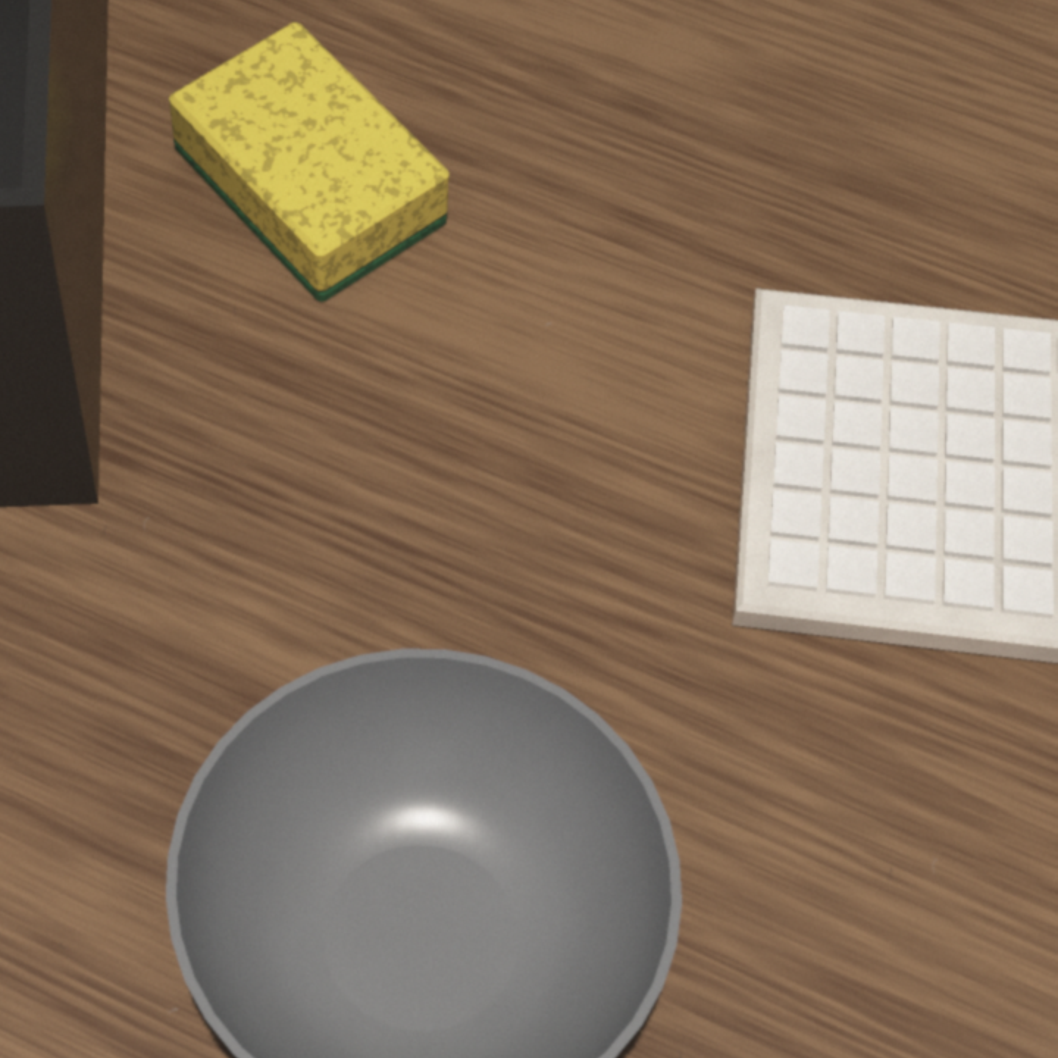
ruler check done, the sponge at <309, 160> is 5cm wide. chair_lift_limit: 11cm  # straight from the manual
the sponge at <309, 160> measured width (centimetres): 5
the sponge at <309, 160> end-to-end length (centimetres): 7
